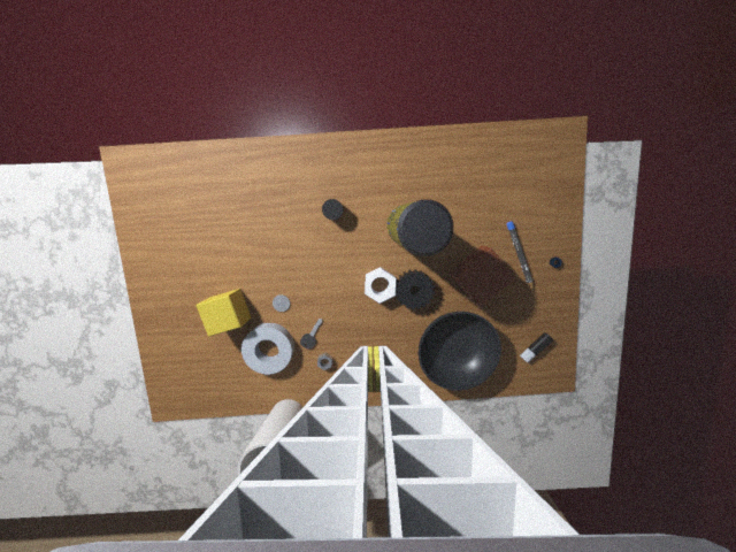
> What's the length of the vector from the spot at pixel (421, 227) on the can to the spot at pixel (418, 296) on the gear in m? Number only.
0.149
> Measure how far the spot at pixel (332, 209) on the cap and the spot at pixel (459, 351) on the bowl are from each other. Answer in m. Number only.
0.259
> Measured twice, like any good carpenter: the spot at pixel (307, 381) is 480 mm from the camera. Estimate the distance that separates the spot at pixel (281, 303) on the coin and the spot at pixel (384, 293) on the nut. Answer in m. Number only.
0.141
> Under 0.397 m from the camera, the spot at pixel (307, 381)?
No
